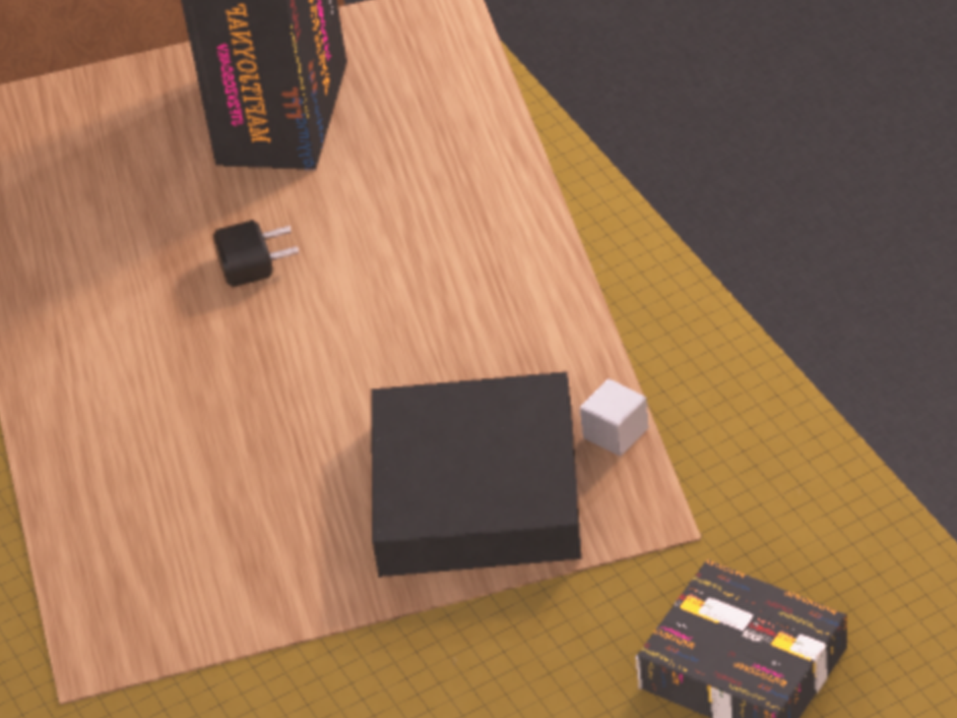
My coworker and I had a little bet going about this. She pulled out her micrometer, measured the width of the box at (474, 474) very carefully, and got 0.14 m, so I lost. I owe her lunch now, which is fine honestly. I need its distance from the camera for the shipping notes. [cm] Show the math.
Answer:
Actual size = 14.0 cm (given)
Edge pixels: (373, 483), (573, 465)
Size in the image = sqrt((573 - 373)**2 + (483 - 465)**2) = 201 px
Focal length ~ 3290 px
Depth = focal length * actual size / size in the image = 3290 * 14.0 / 201 = 229.2 cm
